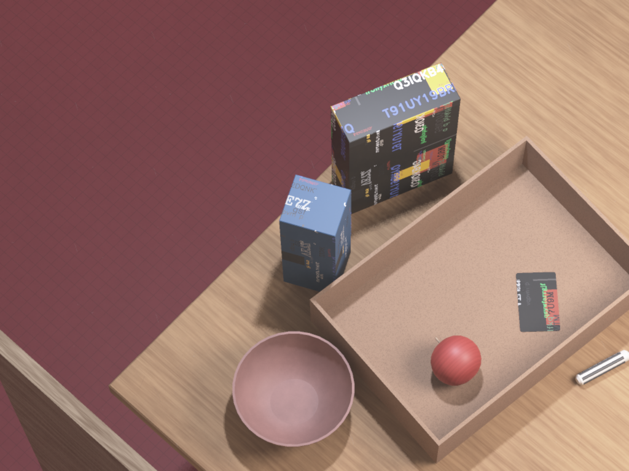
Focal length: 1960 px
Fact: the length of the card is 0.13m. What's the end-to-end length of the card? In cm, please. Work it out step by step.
Real size ~ 13.0 cm (as stated)
Answer: 13.0 cm
